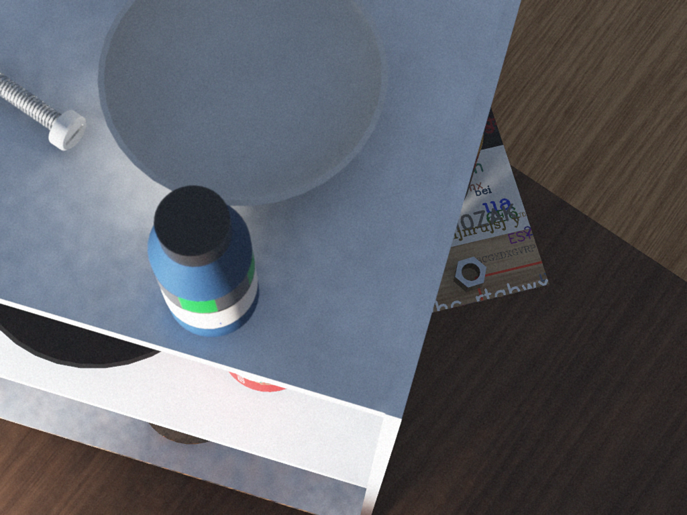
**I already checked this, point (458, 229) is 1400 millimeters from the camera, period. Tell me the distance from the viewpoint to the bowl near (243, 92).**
765 millimeters.

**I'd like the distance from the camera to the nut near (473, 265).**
1373 millimeters.

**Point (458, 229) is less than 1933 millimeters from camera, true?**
Yes.

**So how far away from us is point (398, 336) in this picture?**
717 millimeters.

